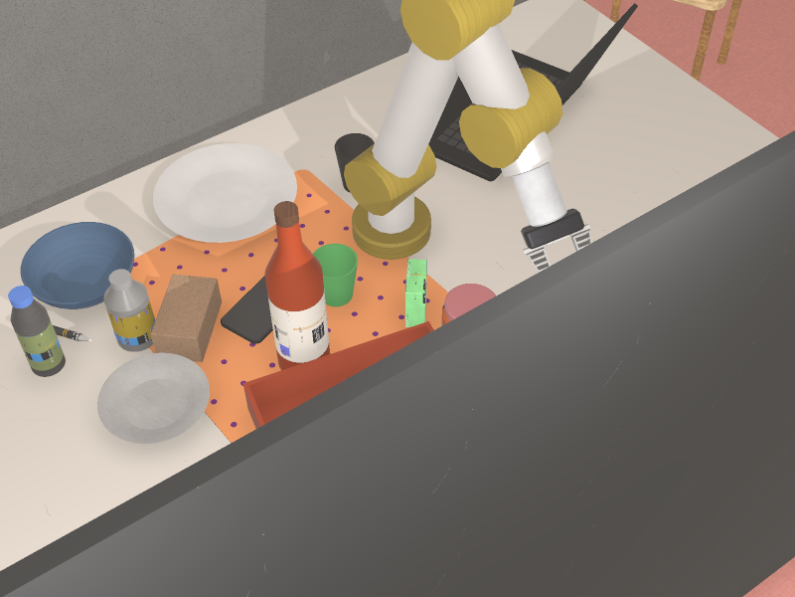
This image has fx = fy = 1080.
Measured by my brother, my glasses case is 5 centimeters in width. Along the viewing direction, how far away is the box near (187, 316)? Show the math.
True size ~ 8.1 cm
Edges: (160, 307), (214, 324)
Size in pixels = sqrt((214 - 160)**2 + (324 - 307)**2) = 57 px
Distance from the camera = focal length * true size / size in pixels = 1080 * 8.1 / 57 = 153.5 cm
